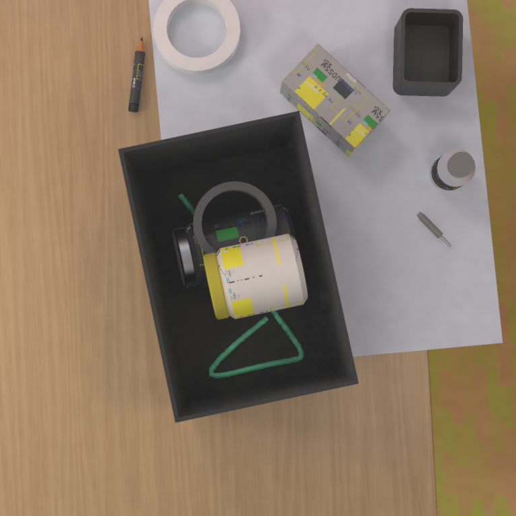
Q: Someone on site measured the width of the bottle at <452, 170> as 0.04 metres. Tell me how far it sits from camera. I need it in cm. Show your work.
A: True size = 4.0 cm (from the question)
Edge pixels: (442, 155), (462, 185)
Size in pixels = sqrt((462 - 442)^2 + (185 - 155)^2) = 36 px
Focal length: about 1160 px
Depth = focal length * true size / size in pixels = 1160 * 4.0 / 36 = 128.9 cm
